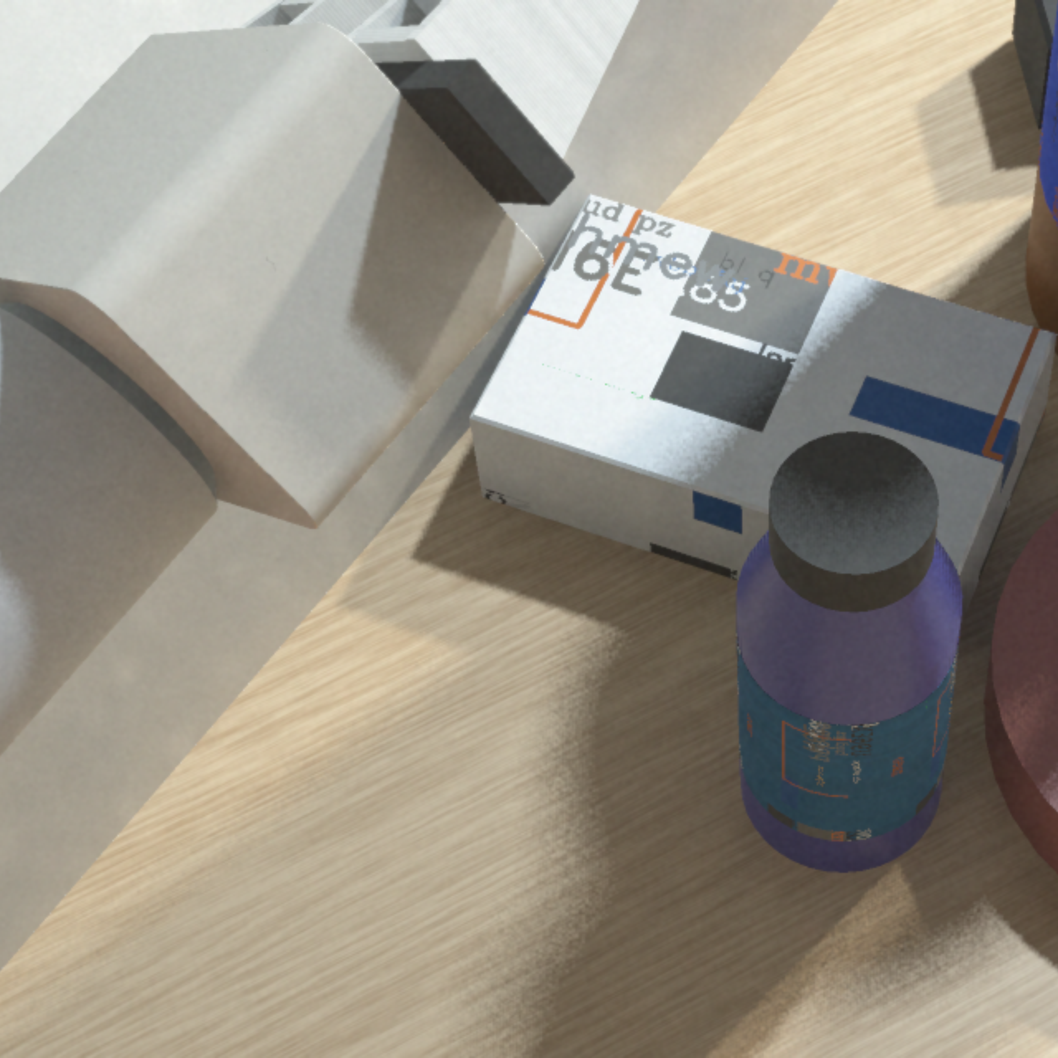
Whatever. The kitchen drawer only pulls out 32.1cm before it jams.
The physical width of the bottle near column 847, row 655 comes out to 4.1cm.
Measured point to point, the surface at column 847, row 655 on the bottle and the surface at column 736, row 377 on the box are 11.3cm apart.
